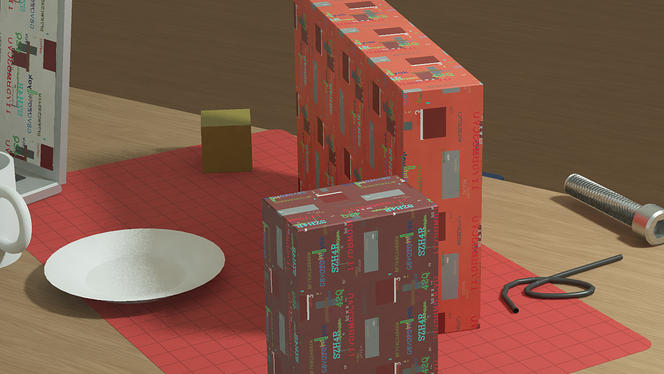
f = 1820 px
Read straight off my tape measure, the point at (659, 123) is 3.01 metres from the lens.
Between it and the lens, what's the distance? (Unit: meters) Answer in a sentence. The depth is 3.01m.
